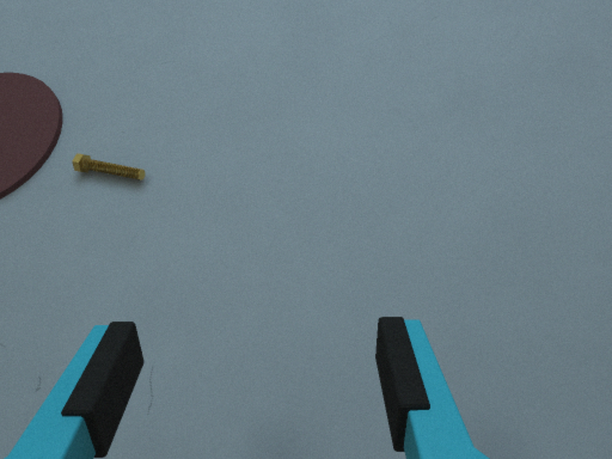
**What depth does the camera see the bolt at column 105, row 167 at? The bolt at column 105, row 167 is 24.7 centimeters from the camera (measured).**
24.7 centimeters

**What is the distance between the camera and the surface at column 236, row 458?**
18.3 centimeters

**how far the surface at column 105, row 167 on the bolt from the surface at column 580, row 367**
24 centimeters

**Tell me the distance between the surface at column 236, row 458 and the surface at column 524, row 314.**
13.2 centimeters

